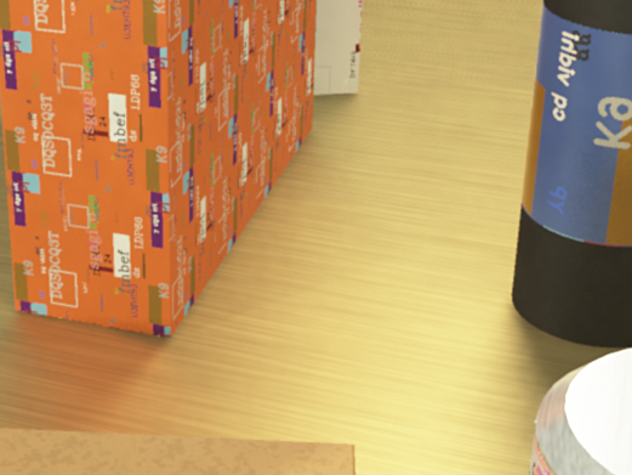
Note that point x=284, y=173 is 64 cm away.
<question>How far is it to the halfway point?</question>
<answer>32 cm</answer>
